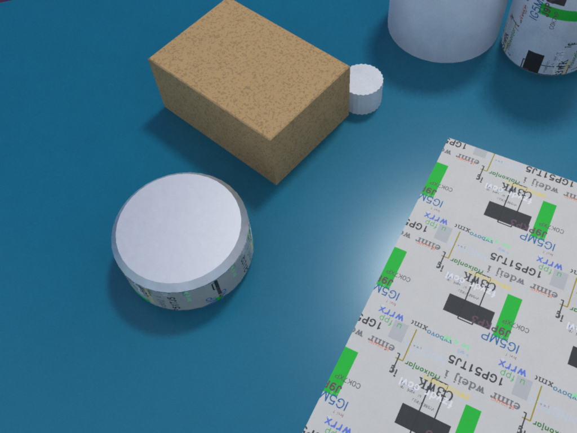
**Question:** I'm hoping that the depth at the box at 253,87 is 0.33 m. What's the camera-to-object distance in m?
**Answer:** 0.408 m

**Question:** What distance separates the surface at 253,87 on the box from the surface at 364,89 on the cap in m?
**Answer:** 0.085 m

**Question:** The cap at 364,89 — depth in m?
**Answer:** 0.44 m

